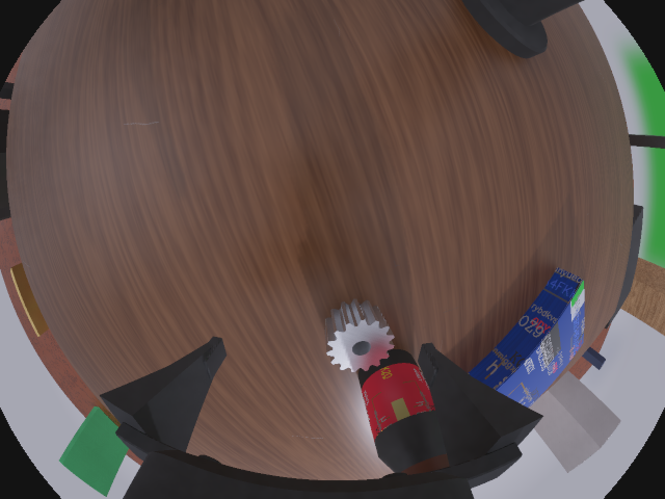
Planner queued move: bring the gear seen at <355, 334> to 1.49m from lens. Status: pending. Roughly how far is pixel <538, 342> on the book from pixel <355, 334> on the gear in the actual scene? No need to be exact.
0.16m

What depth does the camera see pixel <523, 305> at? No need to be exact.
0.15m

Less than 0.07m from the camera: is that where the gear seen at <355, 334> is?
Nope

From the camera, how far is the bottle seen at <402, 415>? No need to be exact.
0.09m

